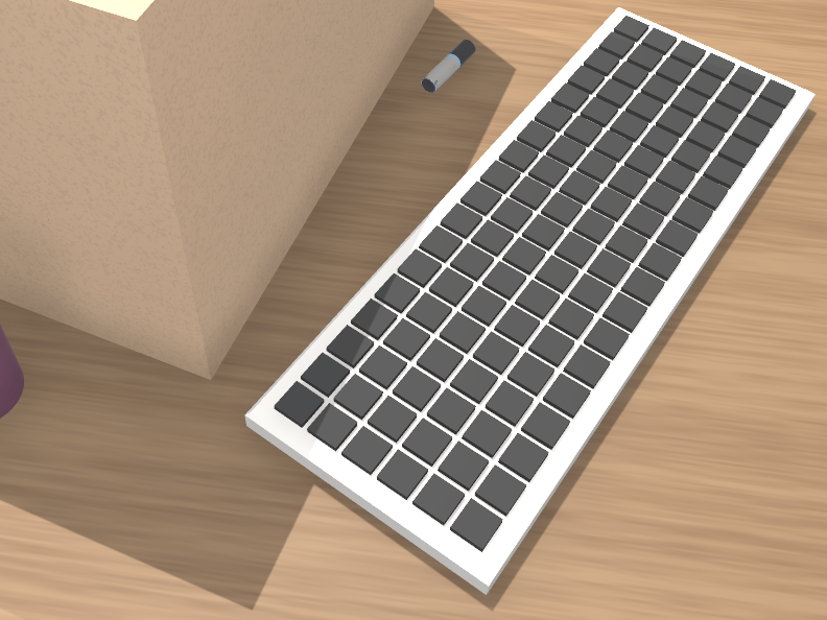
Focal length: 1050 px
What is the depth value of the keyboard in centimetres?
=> Looks like 51.5cm.
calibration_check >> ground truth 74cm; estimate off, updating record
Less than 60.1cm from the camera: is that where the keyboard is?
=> No
